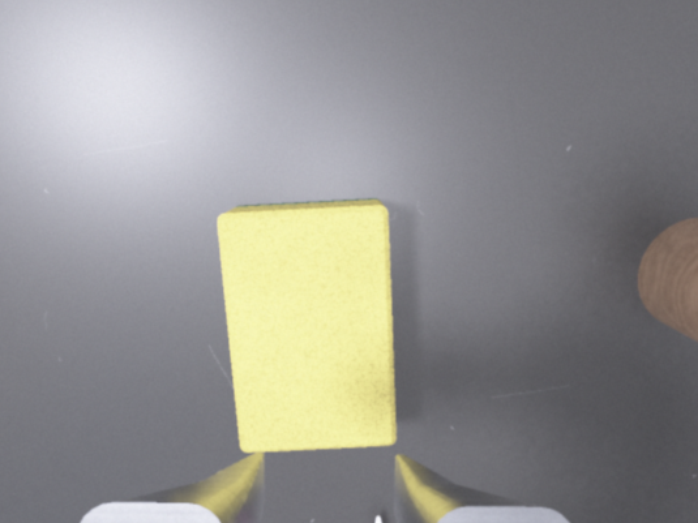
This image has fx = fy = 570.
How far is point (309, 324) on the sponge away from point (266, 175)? ~6.9 centimetres
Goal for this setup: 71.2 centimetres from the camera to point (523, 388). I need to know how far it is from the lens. ~26.8 centimetres
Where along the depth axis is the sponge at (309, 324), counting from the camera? ~22.4 centimetres
